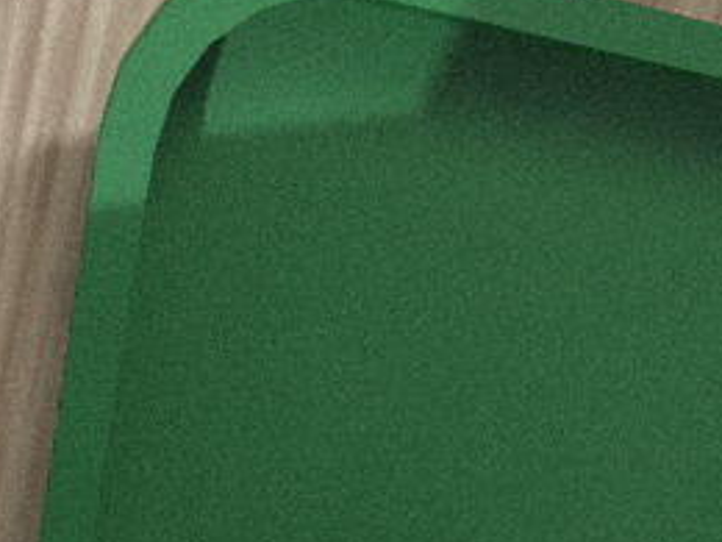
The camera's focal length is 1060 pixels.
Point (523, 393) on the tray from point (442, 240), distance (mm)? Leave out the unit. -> 28
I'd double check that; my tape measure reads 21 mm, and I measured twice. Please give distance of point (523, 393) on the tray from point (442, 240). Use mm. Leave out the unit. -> 21
